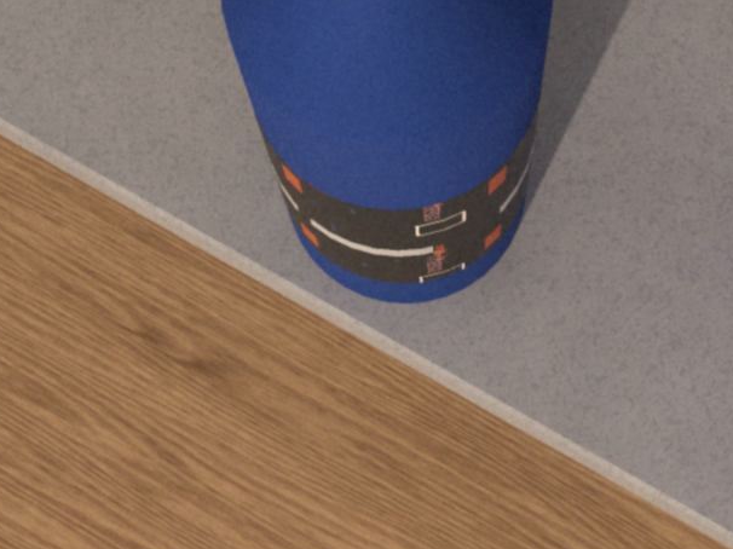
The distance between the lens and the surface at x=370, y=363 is 1.42 meters.
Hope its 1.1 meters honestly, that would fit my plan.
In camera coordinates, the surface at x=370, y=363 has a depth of 1.42 meters.
